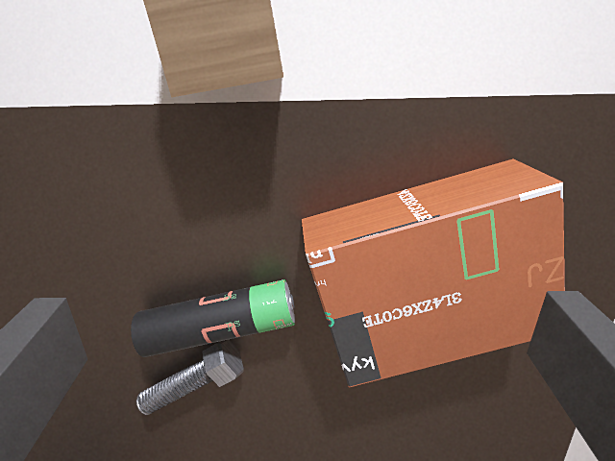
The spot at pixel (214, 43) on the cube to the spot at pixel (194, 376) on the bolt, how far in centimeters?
Roughly 14.8 centimeters in a straight line.
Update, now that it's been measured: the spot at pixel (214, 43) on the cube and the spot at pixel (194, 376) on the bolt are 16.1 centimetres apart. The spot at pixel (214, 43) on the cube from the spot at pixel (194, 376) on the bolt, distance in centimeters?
The answer is 16.1 centimeters.
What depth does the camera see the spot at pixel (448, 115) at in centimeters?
It's 17.8 centimeters away.
